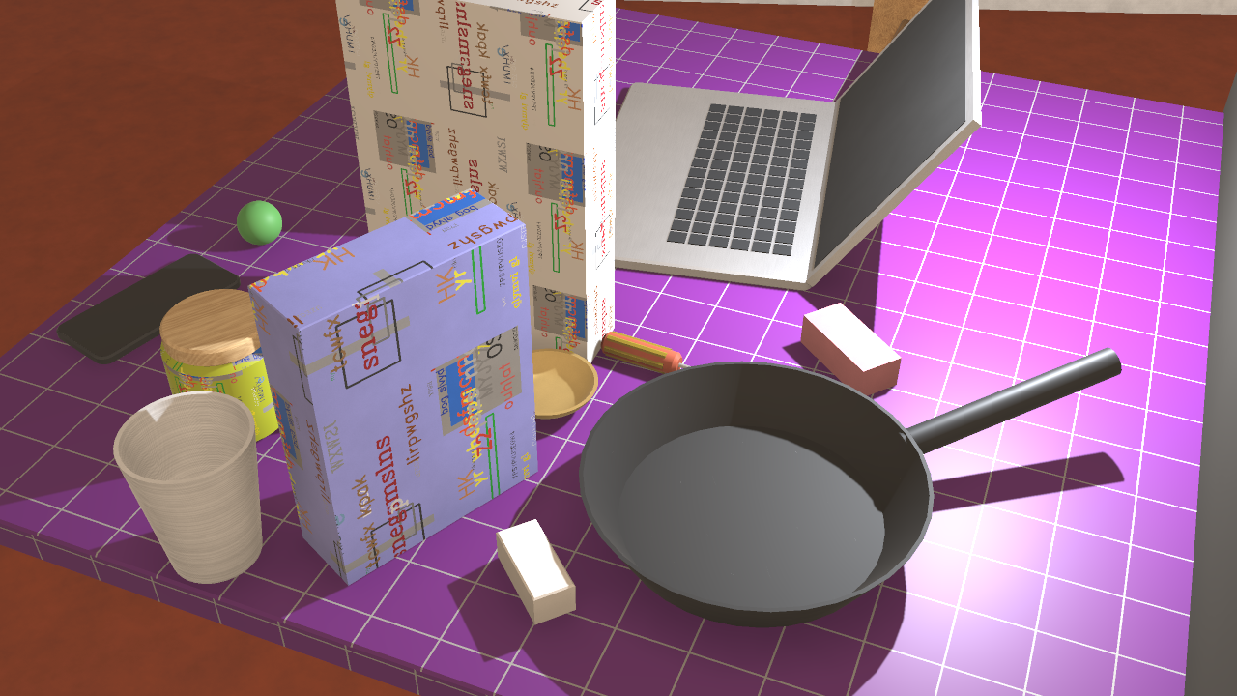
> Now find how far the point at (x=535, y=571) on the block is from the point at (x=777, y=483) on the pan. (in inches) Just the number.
7.8
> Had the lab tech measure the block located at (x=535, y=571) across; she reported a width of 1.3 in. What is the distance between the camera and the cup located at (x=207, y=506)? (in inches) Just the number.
30.7
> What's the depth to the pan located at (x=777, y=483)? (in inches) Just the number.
35.5
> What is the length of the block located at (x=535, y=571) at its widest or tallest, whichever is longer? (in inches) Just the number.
2.6
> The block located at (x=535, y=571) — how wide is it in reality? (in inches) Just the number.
1.3
